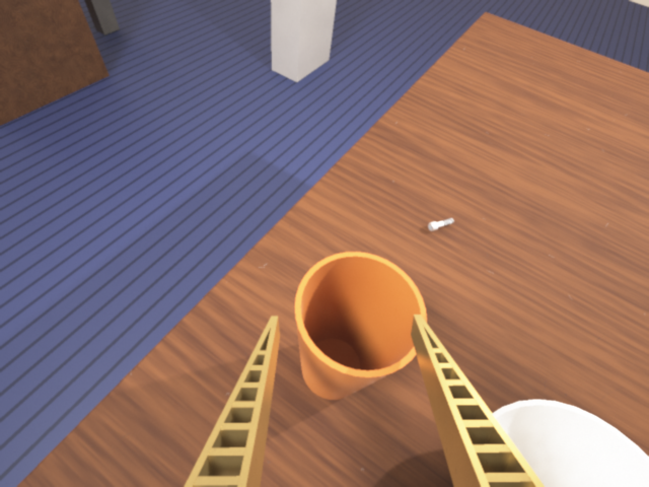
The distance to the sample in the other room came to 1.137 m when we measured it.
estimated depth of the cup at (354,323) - 0.252 m
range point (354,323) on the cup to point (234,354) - 0.096 m
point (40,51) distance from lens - 1.309 m
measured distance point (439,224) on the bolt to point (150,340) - 0.883 m
